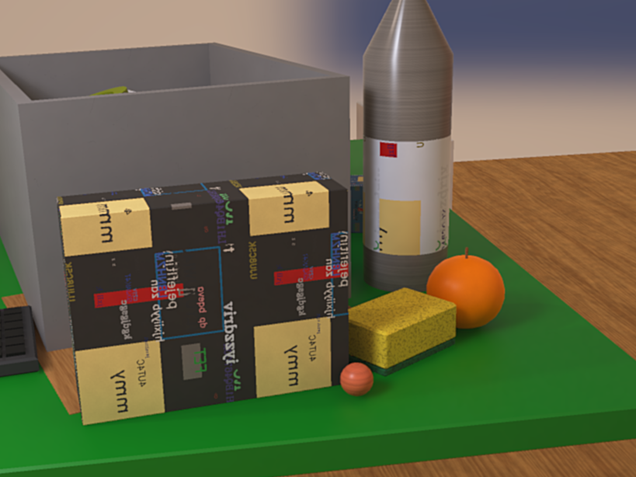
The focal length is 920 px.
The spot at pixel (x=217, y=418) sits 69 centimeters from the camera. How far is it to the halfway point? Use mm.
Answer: 345 mm
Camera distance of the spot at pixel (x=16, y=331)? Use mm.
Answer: about 810 mm
